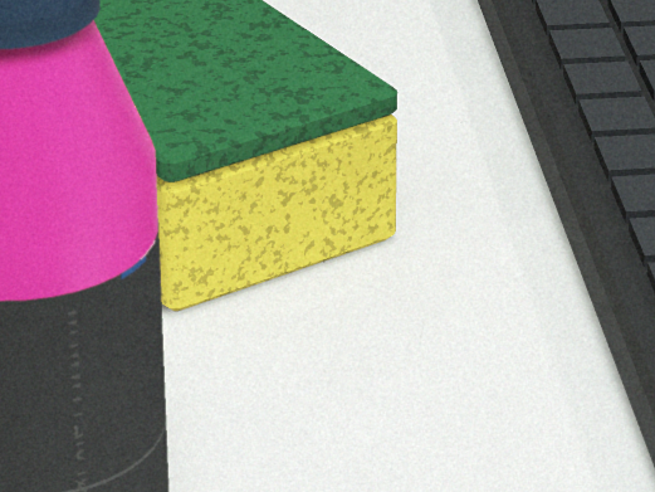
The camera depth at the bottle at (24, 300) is 0.421m.
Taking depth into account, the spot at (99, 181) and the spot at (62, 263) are 0.014m apart.
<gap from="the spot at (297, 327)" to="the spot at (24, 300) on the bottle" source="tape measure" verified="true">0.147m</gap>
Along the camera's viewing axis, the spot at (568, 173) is 0.592m out.
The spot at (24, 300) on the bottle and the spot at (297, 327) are 0.147m apart.
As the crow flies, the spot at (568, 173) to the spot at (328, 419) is 0.097m.
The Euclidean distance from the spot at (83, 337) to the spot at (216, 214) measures 0.134m.
